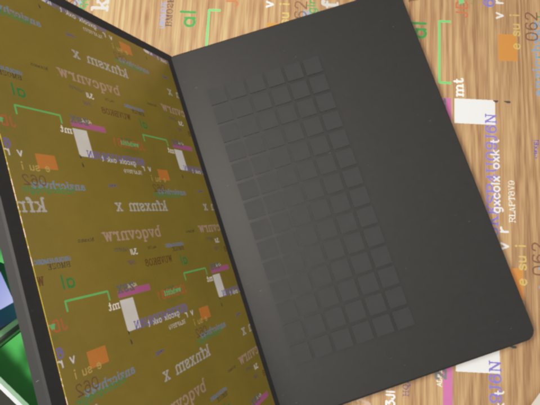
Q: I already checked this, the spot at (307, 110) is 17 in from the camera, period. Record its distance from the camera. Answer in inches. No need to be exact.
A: Based on your figure, 17 in.
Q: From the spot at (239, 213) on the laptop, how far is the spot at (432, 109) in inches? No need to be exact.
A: It comes to 8 in.
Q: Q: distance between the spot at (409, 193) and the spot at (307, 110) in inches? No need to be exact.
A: 5 in
